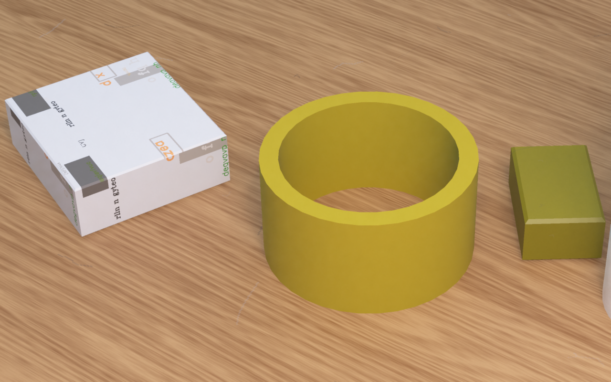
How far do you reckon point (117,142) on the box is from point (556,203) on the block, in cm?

19.7 cm

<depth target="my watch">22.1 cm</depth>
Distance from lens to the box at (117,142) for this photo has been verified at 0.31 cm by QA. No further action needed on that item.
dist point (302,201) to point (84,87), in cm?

15.6 cm

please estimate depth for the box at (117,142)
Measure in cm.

About 68.7 cm, going by the photo. Is 0.31 cm a typo?

